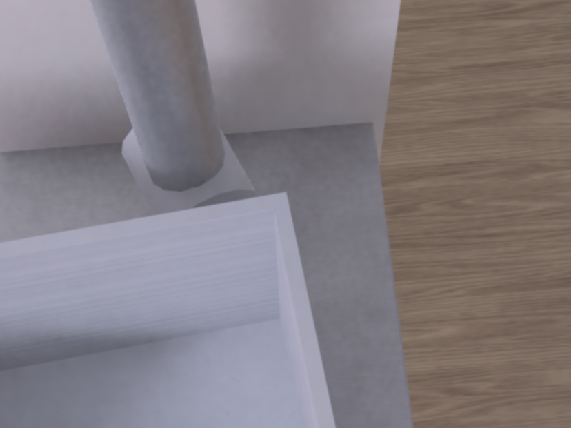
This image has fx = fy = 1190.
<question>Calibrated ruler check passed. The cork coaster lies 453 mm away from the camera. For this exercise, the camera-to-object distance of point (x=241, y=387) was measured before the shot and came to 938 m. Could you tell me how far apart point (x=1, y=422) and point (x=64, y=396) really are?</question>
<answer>52 mm</answer>
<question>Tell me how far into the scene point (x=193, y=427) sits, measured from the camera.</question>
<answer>926 mm</answer>
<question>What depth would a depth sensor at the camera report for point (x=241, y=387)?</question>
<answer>It looks closer to 938 mm, so I'd double-check that 938 m.</answer>
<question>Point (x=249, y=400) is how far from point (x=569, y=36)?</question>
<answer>1411 mm</answer>
